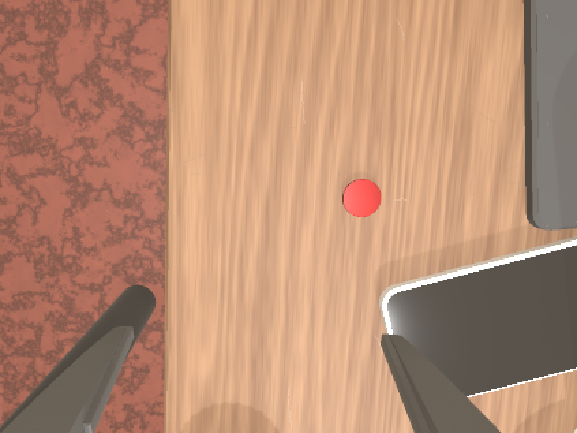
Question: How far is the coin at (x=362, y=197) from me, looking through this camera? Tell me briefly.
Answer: Estimated at 22.1cm.

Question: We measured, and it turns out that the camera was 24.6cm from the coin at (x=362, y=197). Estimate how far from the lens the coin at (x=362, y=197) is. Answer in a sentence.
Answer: It's 24.6cm, as stated.

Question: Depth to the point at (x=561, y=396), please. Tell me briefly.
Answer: 28.2cm.

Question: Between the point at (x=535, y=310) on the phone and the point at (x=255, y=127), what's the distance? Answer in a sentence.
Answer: I get 20.1cm.

